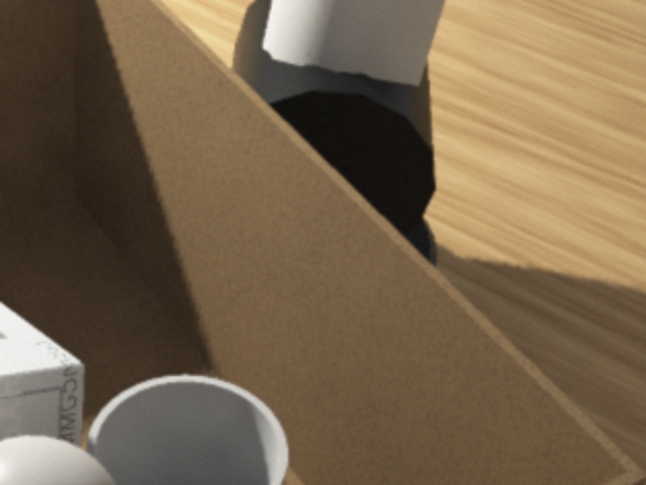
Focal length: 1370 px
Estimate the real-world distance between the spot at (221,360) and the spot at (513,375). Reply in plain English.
It's about 22 cm.

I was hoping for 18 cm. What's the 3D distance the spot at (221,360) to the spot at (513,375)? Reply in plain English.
Looks like 22 cm.

